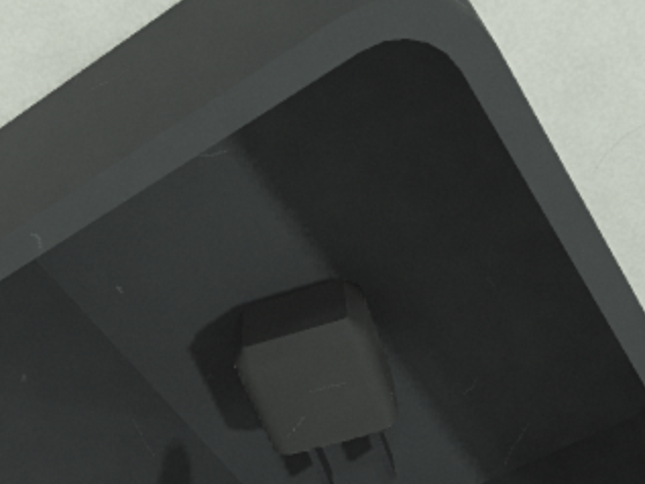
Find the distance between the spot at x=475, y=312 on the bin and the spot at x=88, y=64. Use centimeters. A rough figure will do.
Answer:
8
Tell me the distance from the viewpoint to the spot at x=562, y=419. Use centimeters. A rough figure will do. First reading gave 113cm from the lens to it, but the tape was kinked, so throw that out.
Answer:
20
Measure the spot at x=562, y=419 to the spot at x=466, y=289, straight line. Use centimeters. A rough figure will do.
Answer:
4
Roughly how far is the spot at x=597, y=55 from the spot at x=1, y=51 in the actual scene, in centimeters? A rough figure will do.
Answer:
10
